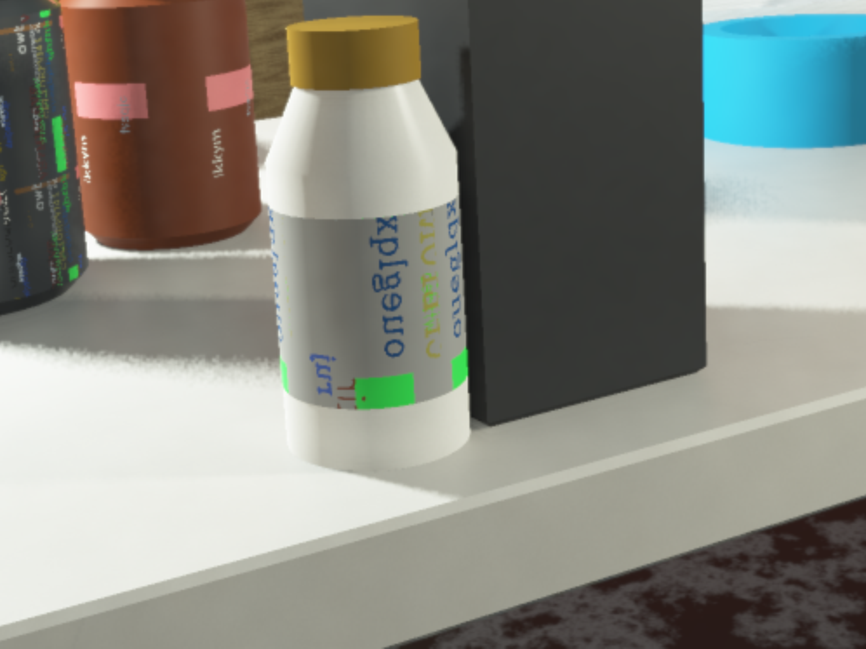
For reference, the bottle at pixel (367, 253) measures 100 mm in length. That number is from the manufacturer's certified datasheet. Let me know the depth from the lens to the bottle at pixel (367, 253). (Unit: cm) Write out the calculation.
Physical span ≈ 10.0 cm, as given
Opposite edges: (353, 18), (378, 470)
Apparent span = sqrt((378 - 353)^2 + (470 - 18)^2) = 453 px
Focal length ≈ 1550 px
Depth = focal length * physical span / apparent span = 1550 * 10.0 / 453 = 34.2 cm
